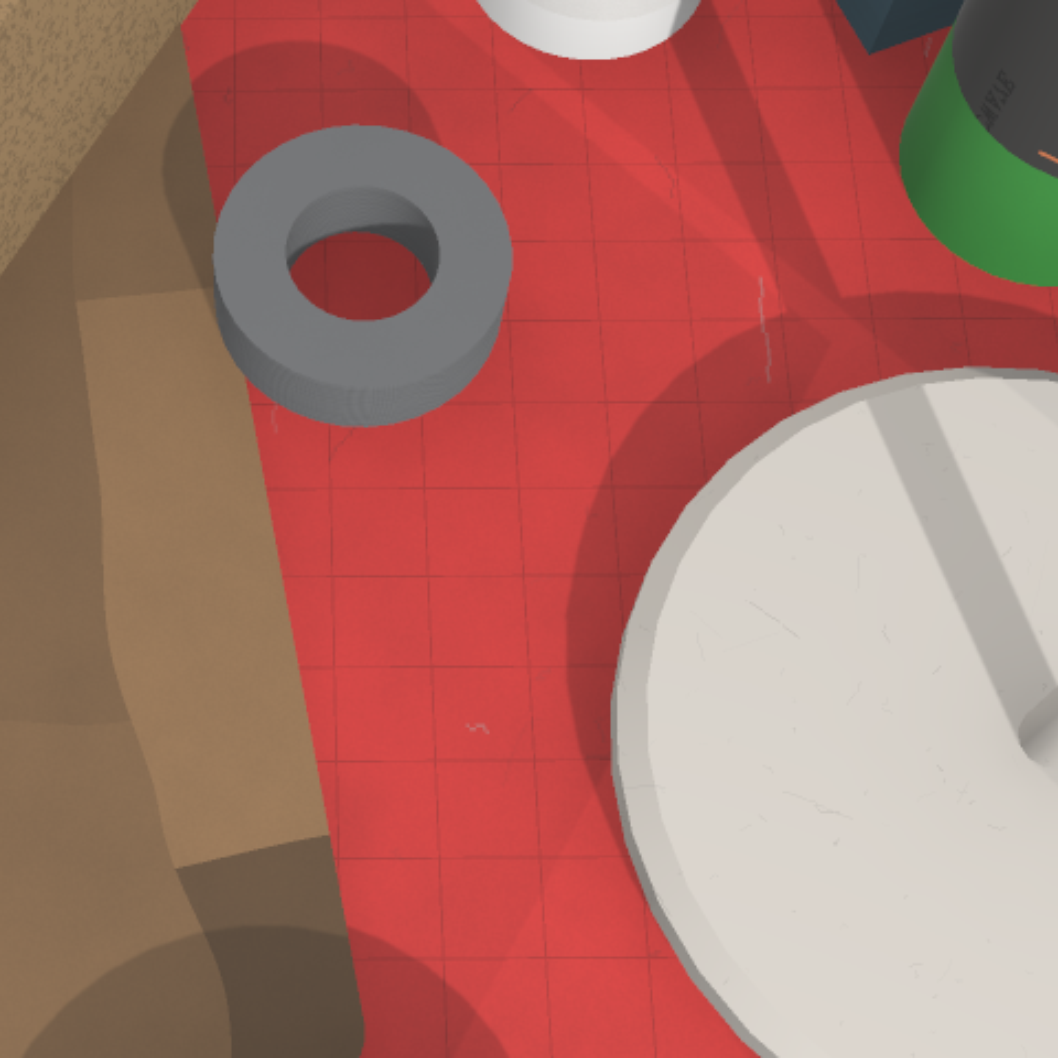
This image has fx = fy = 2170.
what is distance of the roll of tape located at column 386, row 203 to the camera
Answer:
about 46 centimeters
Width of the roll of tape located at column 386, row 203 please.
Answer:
about 6.1 centimeters
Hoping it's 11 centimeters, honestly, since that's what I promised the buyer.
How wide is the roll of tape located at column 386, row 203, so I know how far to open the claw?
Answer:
about 6.1 centimeters
